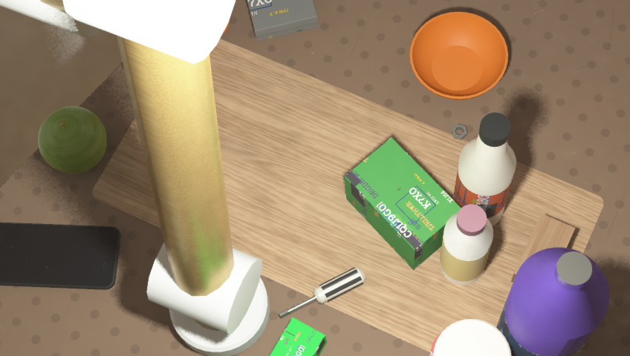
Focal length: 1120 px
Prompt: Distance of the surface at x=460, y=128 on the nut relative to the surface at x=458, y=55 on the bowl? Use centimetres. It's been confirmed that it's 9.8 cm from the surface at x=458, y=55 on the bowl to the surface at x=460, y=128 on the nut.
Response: 9.8 cm.

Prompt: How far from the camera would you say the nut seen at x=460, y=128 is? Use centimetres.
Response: 134.6 cm.

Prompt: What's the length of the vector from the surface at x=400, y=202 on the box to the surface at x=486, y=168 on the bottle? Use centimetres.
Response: 12.5 cm.

